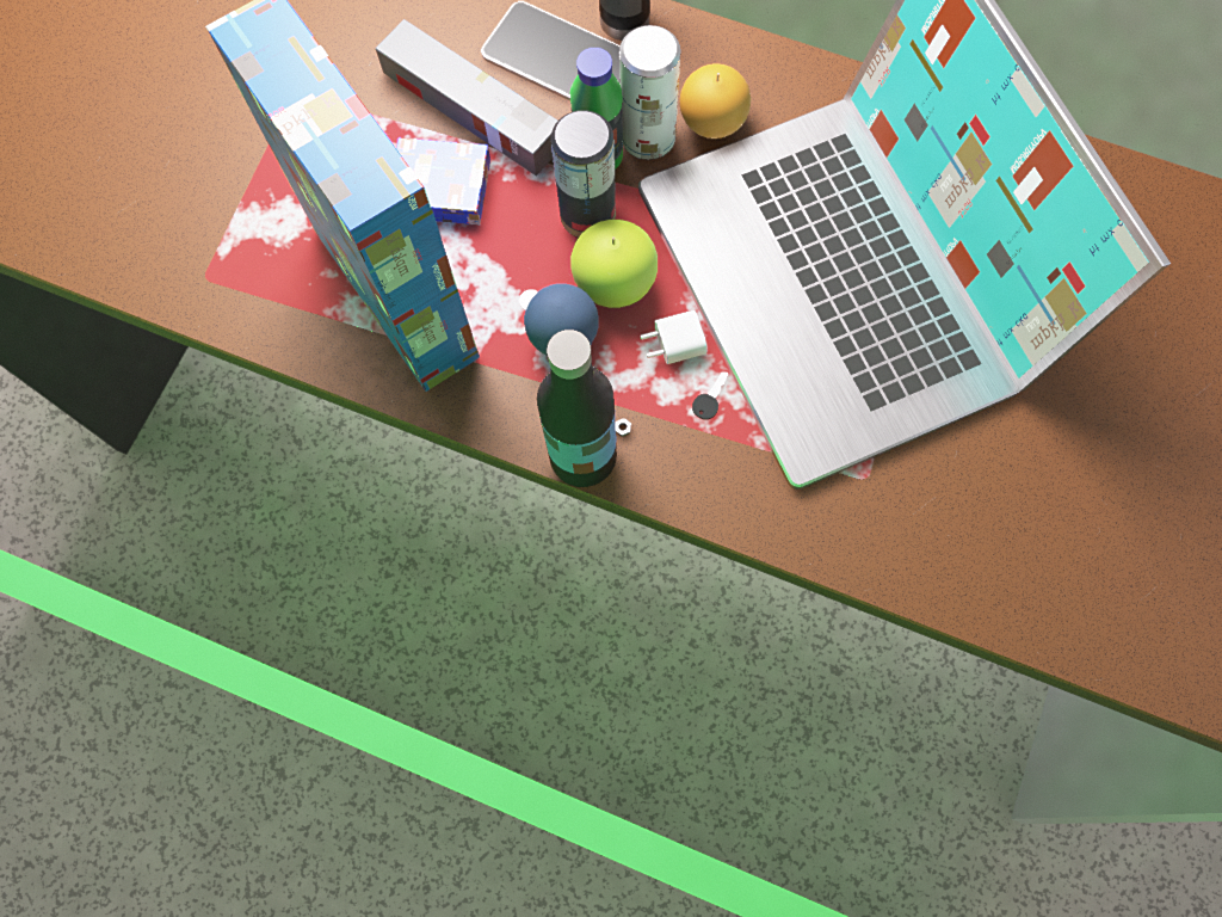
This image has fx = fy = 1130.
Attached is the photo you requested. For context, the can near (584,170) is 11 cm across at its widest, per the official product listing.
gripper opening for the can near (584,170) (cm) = 11
